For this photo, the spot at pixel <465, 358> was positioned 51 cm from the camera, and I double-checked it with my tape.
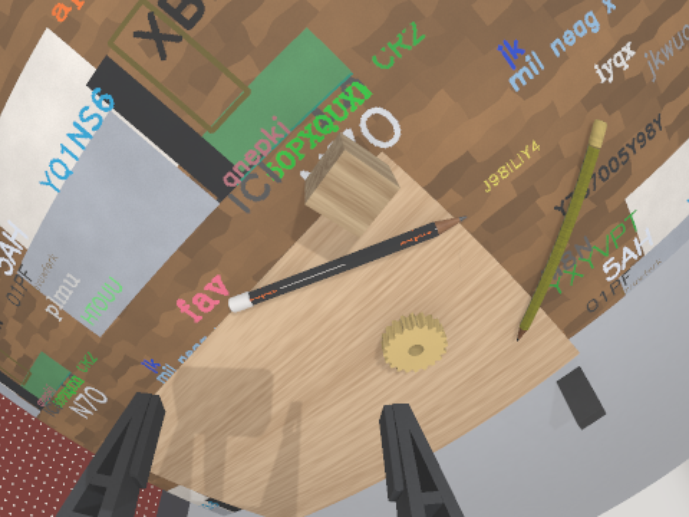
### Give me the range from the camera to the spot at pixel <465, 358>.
51 cm

